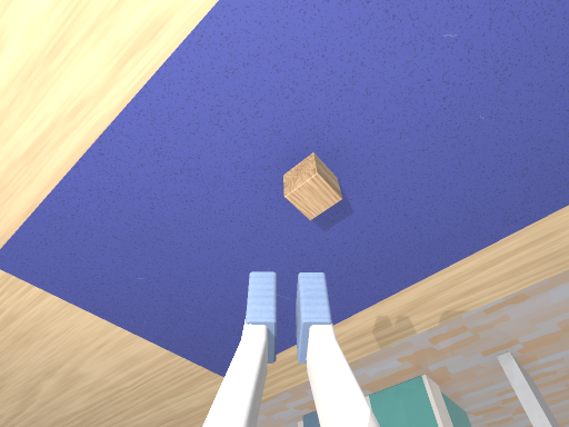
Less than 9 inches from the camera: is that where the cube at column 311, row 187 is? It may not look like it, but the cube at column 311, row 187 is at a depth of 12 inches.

no

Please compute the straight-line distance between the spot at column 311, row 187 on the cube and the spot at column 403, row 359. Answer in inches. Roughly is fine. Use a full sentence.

As the crow flies, the spot at column 311, row 187 on the cube to the spot at column 403, row 359 is 86 inches.

